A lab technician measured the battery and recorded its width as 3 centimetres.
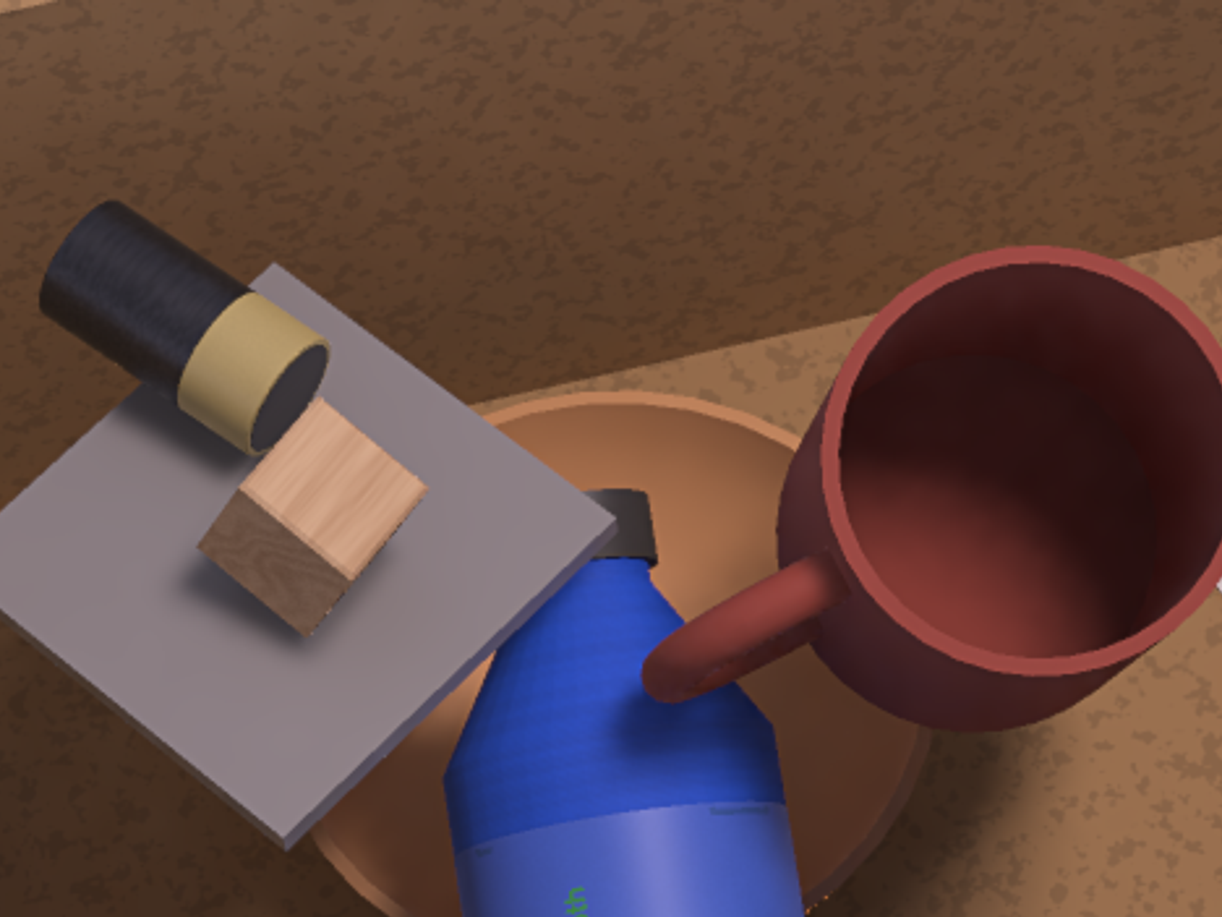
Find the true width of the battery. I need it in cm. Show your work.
True size = 3.0 cm (from the question)
So the width is 3.0 cm.
